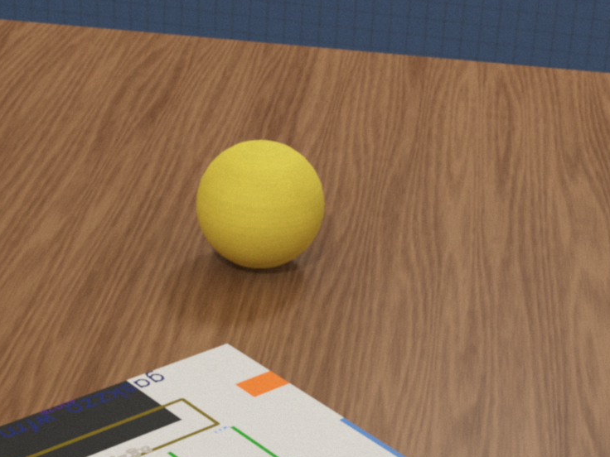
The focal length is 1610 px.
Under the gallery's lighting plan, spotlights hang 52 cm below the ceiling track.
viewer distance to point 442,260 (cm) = 55.5
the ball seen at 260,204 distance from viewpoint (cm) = 51.6
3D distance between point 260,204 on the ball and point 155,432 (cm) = 12.2
